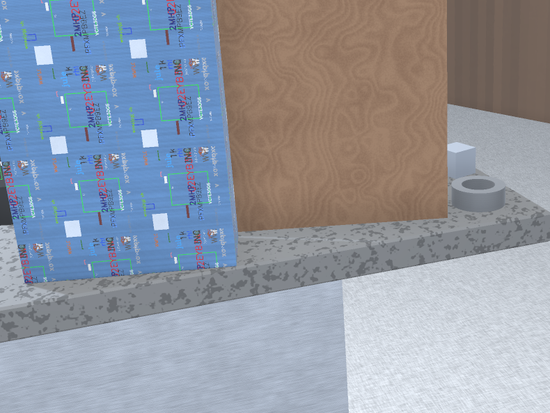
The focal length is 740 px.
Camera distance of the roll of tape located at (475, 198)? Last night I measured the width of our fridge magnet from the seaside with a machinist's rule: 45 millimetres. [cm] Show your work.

Physical span ≈ 5.0 cm
Endpoints: (451, 193), (505, 193)
Apparent span = 505 − 451 = 54 px
Depth = focal length × physical span ÷ apparent span = 740 × 5.0 ÷ 54 = 68.5 cm
